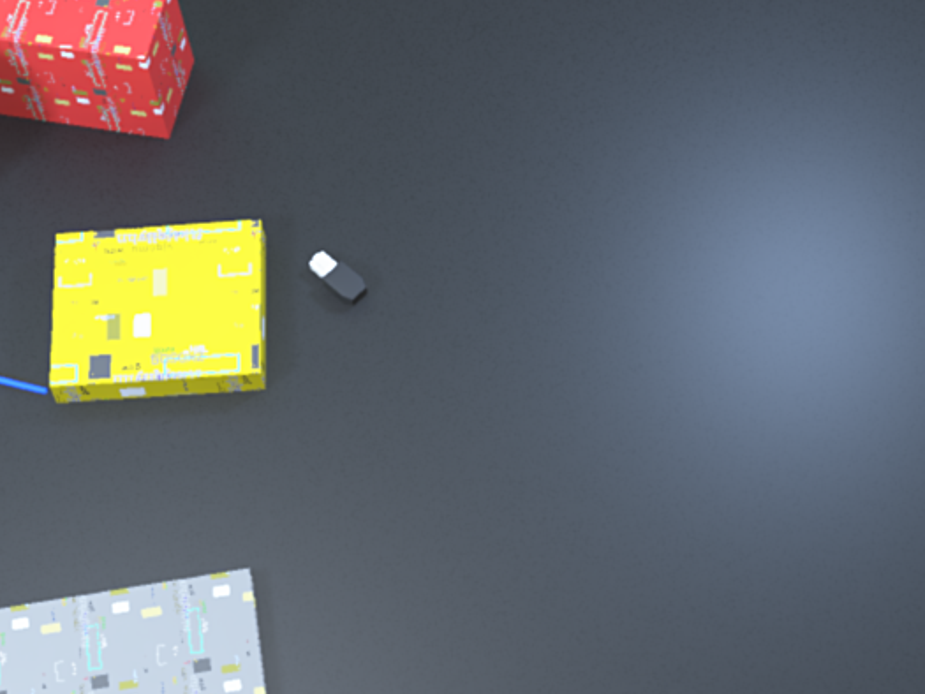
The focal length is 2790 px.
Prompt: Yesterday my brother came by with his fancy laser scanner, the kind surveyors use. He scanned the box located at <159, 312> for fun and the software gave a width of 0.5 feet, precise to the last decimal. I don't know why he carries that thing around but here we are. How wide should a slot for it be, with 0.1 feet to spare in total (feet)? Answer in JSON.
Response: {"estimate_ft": 0.6}

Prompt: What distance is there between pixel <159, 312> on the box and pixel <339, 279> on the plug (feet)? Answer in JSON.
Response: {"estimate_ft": 0.4}

